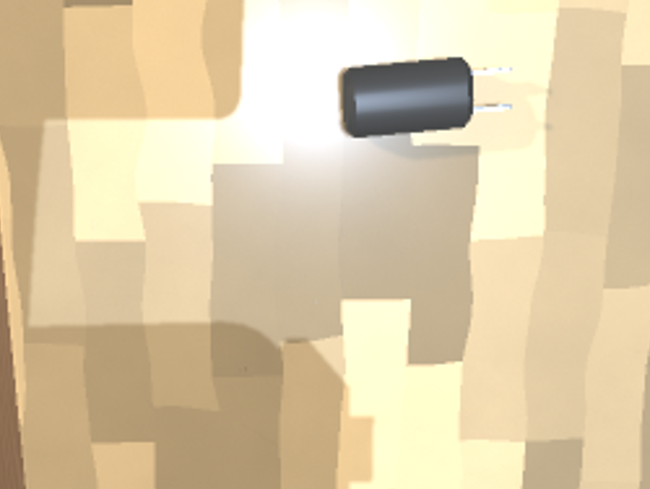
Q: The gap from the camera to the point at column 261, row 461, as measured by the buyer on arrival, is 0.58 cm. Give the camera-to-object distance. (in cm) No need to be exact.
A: Roughly 32 cm. The 0.58 cm figure must have the wrong number or unit.
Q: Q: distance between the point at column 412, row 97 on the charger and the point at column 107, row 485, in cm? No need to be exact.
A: 20 cm.
